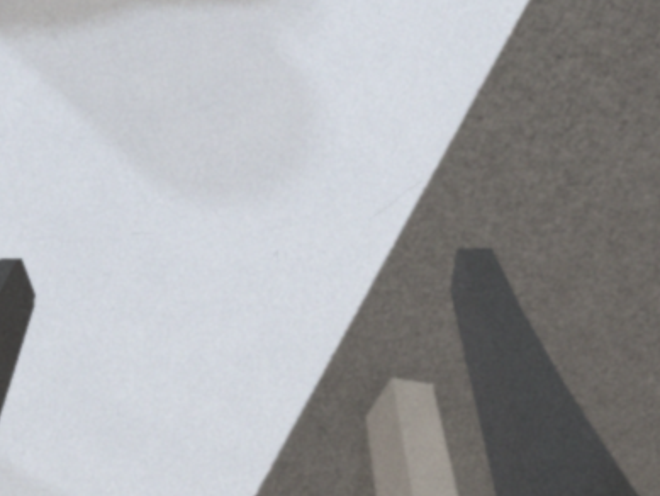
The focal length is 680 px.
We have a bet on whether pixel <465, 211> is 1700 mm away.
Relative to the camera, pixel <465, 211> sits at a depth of 1396 mm.
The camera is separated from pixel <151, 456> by 494 mm.
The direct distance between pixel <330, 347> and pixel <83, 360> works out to 151 mm.
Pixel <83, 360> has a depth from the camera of 417 mm.
